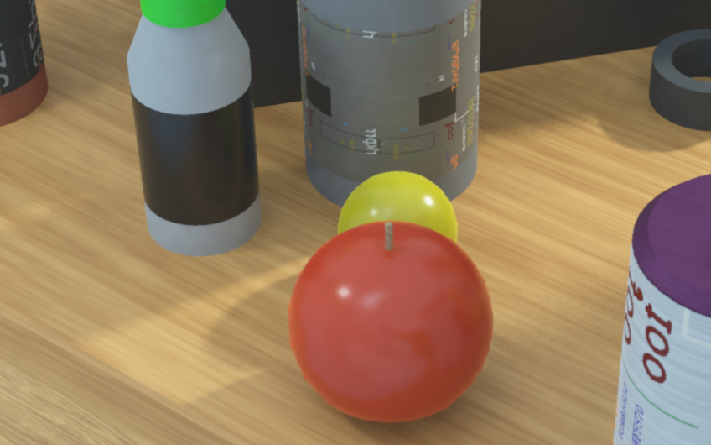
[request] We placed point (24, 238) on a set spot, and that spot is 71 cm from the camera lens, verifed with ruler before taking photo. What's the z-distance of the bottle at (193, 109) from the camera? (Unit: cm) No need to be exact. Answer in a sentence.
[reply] It's 66 cm away.
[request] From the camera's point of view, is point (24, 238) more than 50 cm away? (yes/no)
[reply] Yes
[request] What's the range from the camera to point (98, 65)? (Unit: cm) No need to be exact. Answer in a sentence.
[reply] The depth is 80 cm.
